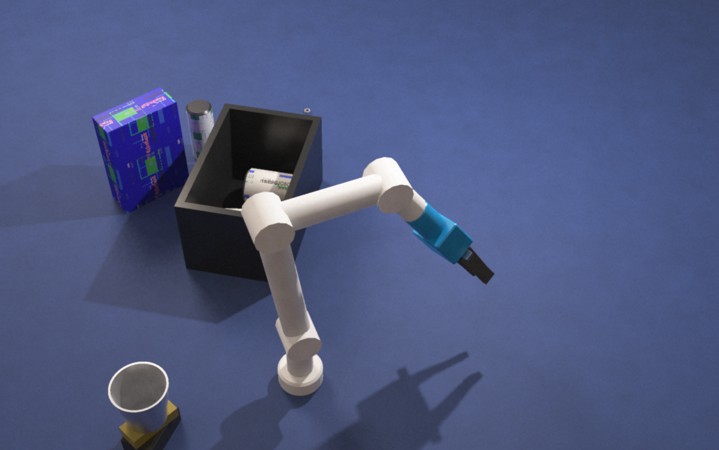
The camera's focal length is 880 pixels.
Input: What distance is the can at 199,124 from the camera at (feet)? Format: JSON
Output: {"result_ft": 6}
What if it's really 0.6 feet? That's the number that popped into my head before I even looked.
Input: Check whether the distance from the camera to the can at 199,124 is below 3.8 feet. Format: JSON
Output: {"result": false}
